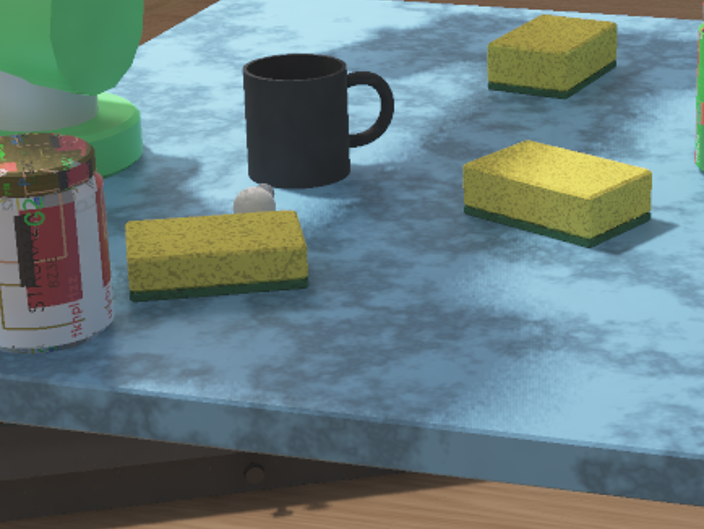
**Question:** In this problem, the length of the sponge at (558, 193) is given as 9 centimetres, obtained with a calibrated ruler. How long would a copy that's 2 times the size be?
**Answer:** 18 centimetres

